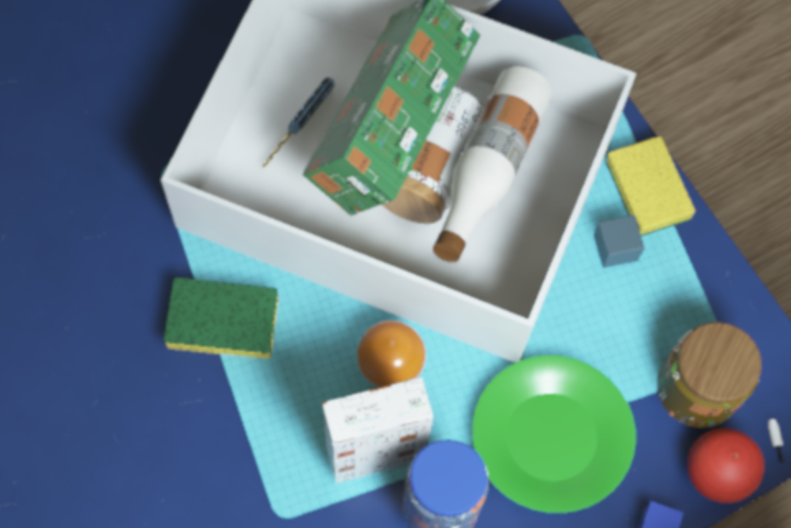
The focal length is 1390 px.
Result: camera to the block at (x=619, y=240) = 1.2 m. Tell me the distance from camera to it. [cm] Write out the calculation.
Depth = 120.0 cm (your figure)
So the depth is 120.0 cm.
